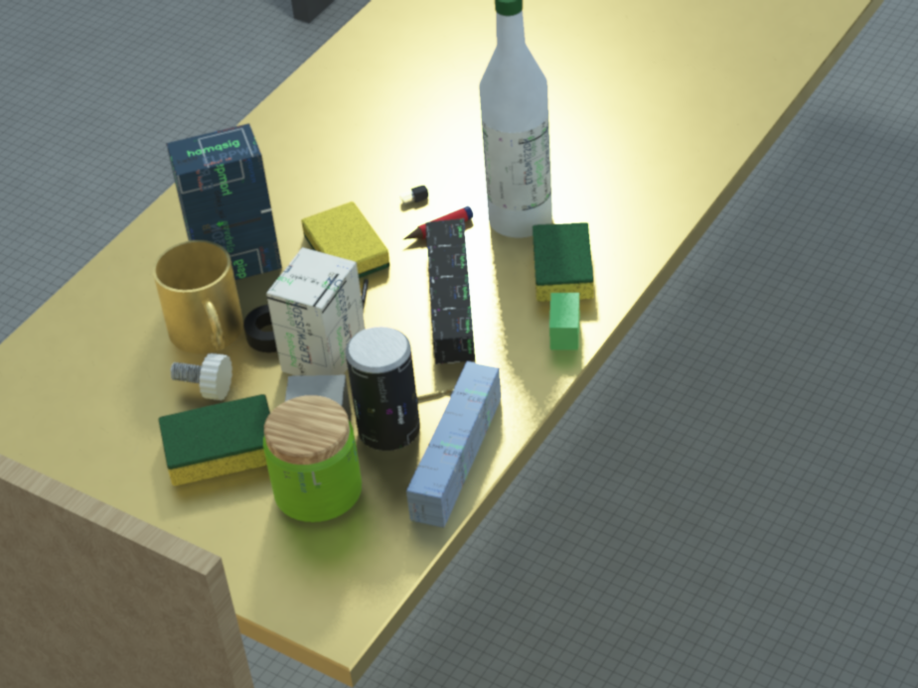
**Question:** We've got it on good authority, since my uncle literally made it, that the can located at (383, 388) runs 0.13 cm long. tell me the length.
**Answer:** I think there's been a mix-up: it looks like 0.13 m, not 0.13 cm.

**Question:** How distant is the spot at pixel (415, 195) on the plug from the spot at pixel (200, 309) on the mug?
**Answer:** 0.33 m

